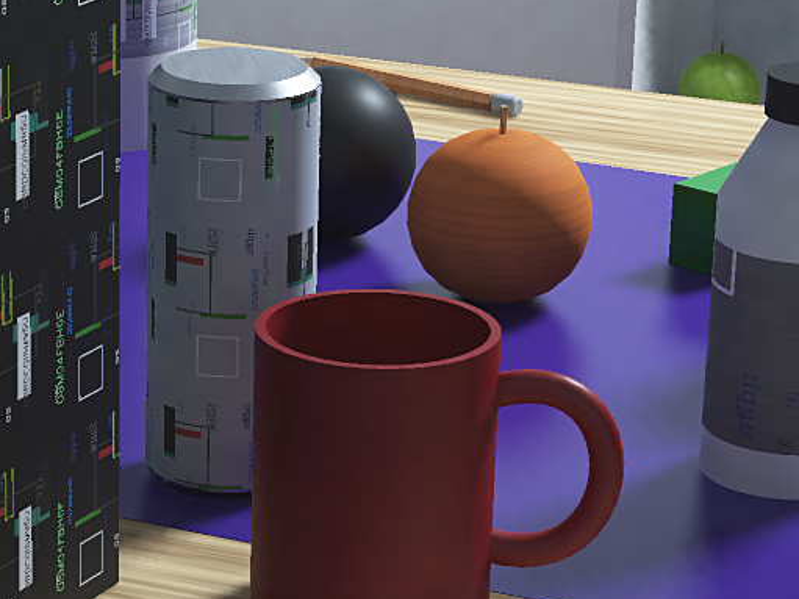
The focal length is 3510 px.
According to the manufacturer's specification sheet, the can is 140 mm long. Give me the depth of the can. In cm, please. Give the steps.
Physical span ≈ 14.0 cm (given)
Opposite edges: (231, 499), (234, 47)
Span in pixels = sqrt((234 - 231)^2 + (499 - 47)^2) = 452 px
Distance = focal length * physical span / span in pixels = 3510 * 14.0 / 452 = 108.7 cm
